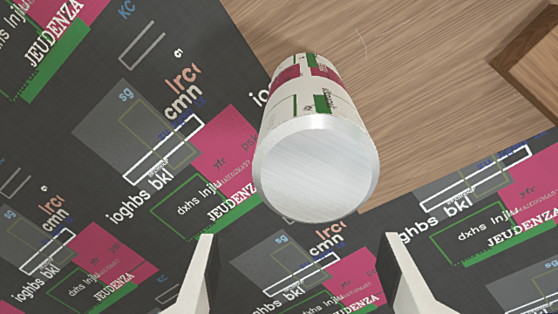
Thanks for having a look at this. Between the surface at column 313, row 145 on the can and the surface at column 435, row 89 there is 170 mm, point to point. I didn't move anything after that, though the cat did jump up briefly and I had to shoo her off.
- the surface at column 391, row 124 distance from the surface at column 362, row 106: 29 mm
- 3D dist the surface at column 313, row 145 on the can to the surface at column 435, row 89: 170 mm
